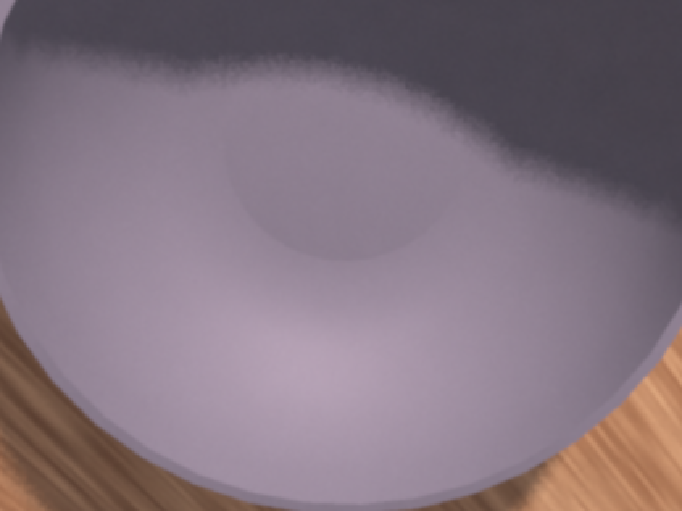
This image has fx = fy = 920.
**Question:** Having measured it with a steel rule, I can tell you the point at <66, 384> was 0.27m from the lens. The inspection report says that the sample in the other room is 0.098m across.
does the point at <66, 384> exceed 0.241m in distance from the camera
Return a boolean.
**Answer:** True

